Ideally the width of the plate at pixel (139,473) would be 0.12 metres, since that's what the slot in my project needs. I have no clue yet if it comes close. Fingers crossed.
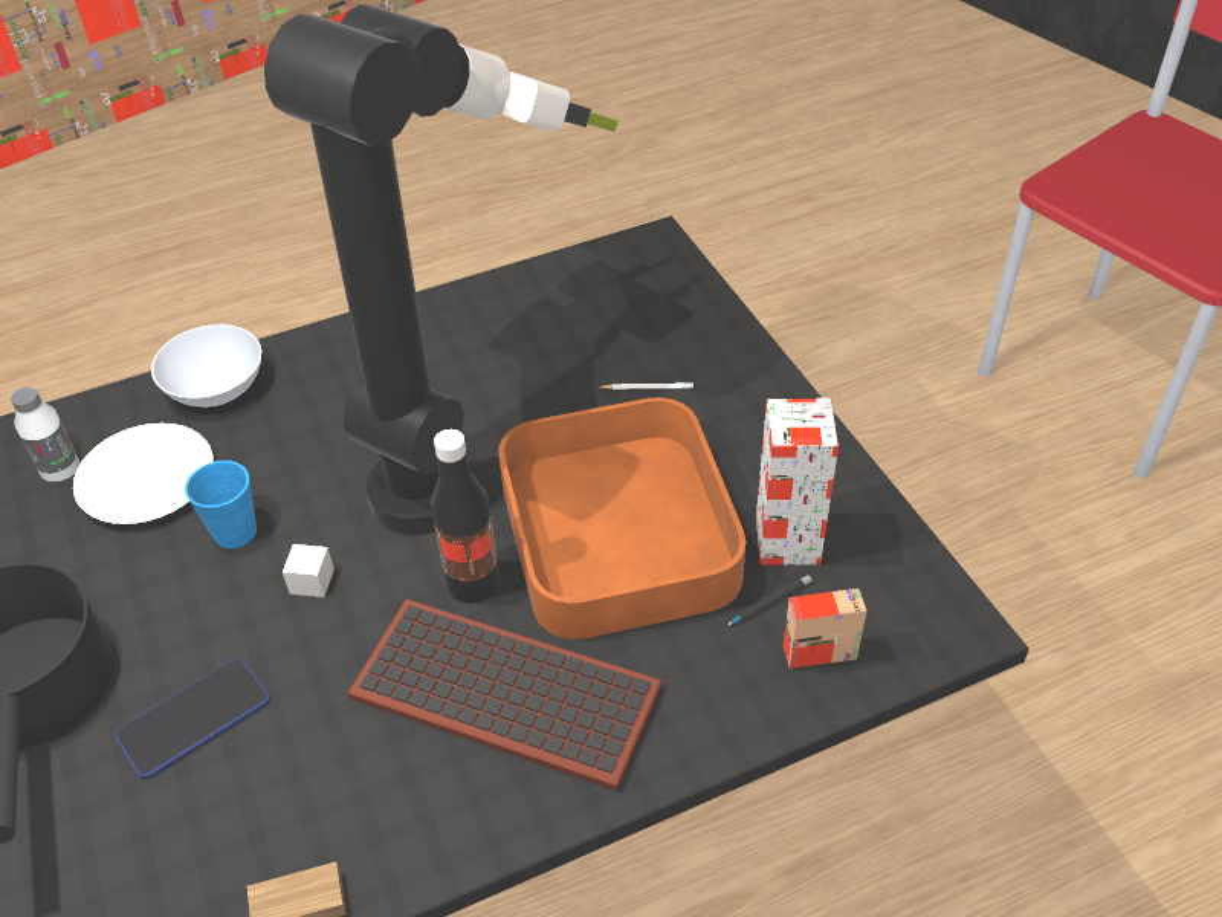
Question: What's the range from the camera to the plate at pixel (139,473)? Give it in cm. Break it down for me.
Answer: True size ≈ 16.1 cm
Opposite edges: (76, 495), (209, 451)
Size in pixels = √((209 - 76)² + (495 - 451)²) = 140 px
Focal length ≈ 1280 px
Depth = focal length × true size / size in pixels = 1280 × 16.1 / 140 = 147.2 cm
